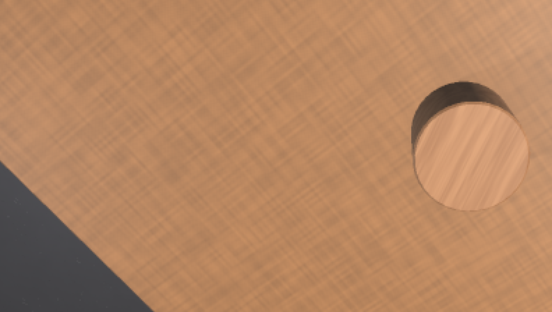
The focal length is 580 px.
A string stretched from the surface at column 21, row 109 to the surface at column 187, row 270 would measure 11.3 centimetres.
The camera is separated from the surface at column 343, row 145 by 28.7 centimetres.
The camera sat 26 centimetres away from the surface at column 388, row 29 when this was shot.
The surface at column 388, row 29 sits 26 centimetres from the camera.
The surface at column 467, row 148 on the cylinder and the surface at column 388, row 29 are 6.8 centimetres apart.
